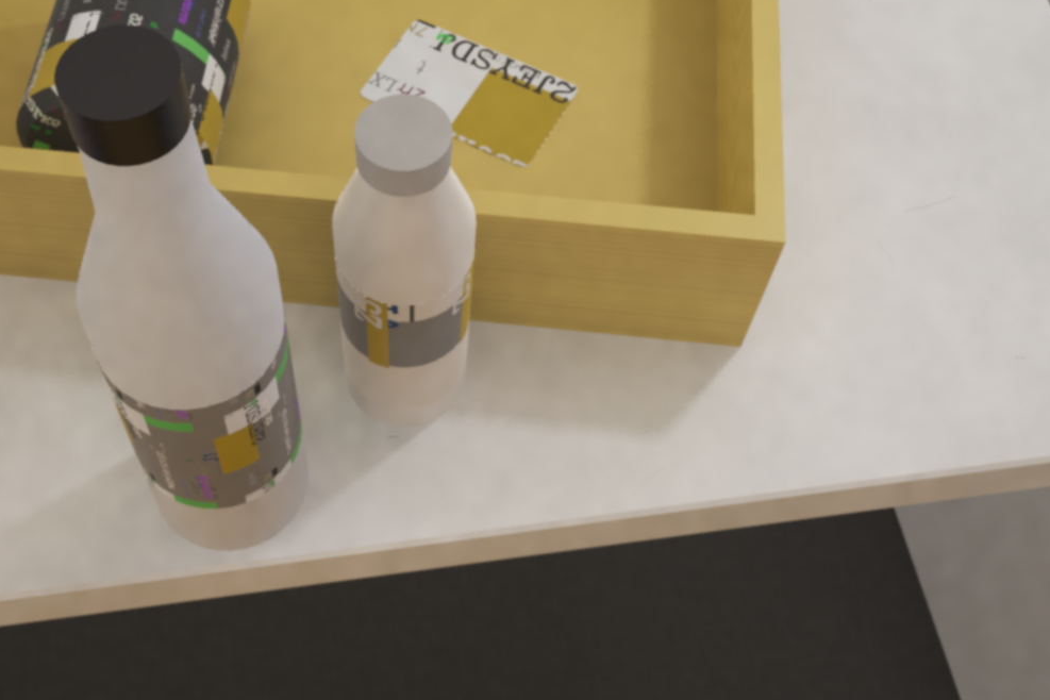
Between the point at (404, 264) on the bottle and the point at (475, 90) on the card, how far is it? 20.2 centimetres.
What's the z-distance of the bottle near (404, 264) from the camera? 43.2 centimetres.
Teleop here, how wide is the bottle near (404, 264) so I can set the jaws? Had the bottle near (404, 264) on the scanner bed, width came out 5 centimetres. 5 centimetres.
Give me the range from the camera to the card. 66.4 centimetres.
